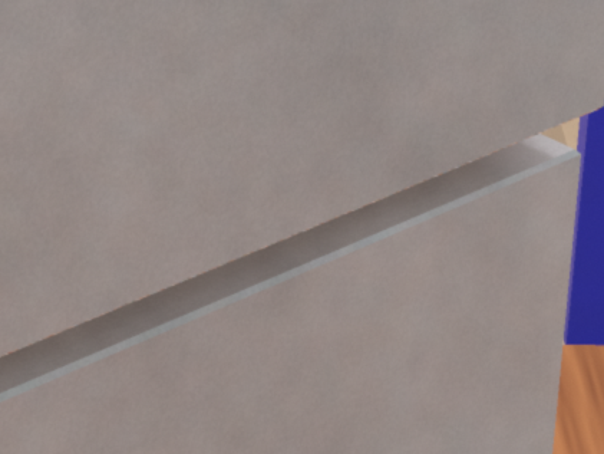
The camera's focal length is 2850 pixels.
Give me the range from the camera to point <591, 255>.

2.301m

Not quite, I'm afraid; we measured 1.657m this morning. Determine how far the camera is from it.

1.657m

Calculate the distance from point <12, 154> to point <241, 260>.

0.058m

